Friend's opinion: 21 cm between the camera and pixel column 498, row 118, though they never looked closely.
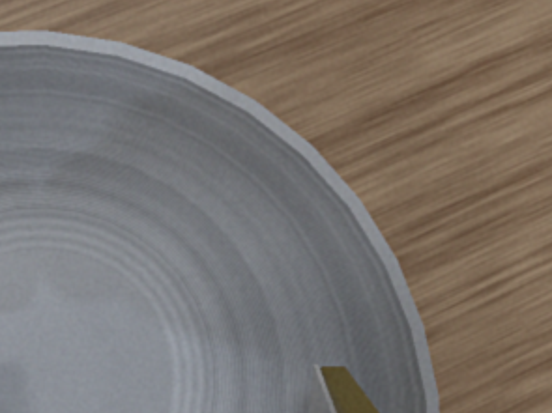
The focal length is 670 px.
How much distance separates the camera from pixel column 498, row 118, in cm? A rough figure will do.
Approx. 23 cm

